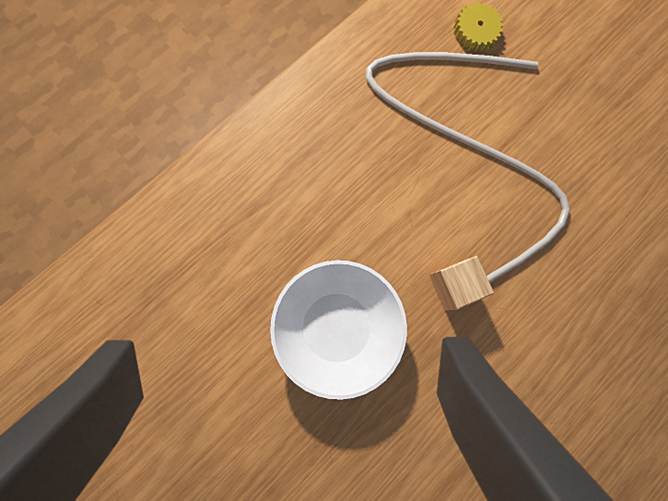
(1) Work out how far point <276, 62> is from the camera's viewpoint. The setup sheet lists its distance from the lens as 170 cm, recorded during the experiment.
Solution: 170 cm, going by the figure you gave.
